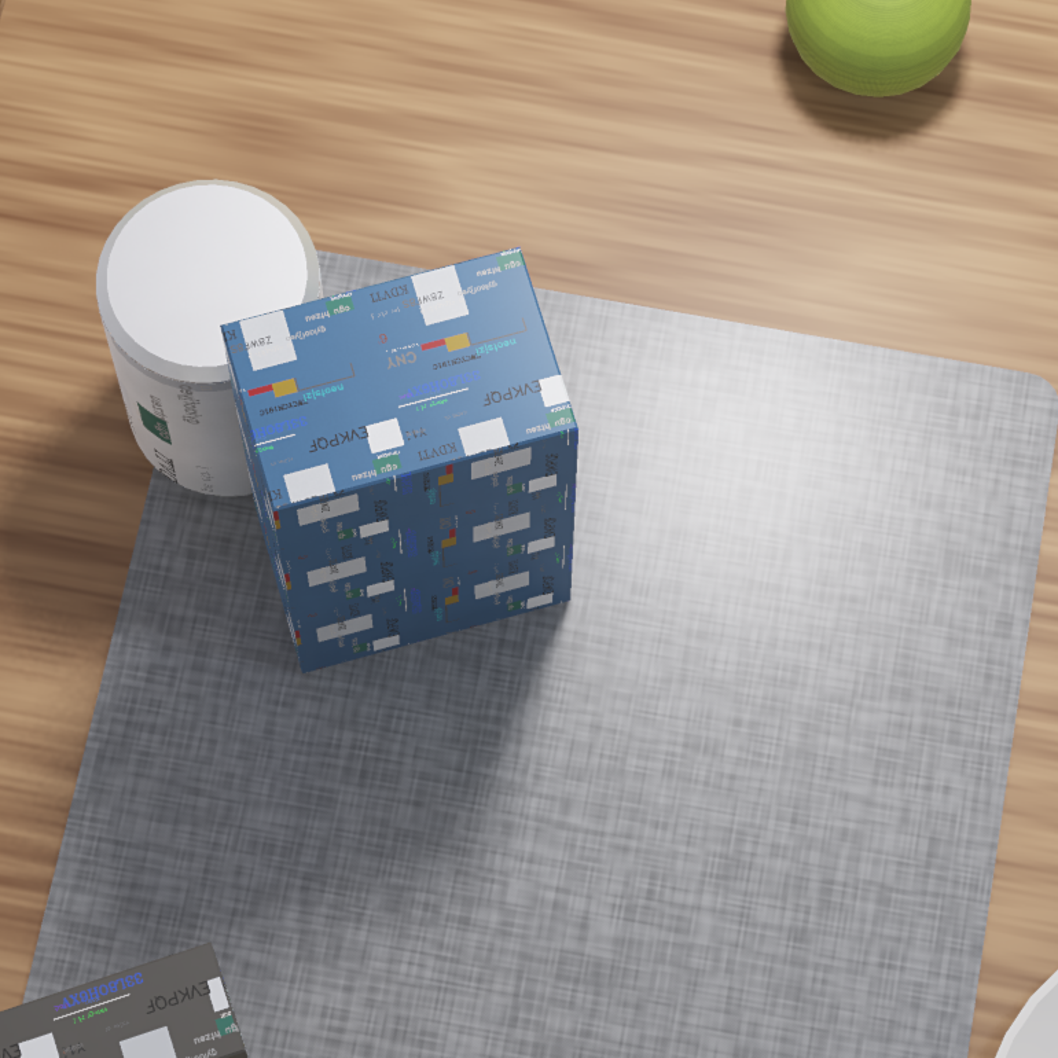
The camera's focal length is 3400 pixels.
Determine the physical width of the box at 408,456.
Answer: The box at 408,456: about 10.2 centimeters.
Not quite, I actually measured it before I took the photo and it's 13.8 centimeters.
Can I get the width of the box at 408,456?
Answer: 13.8 centimeters
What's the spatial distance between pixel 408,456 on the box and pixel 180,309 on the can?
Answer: 15.6 centimeters
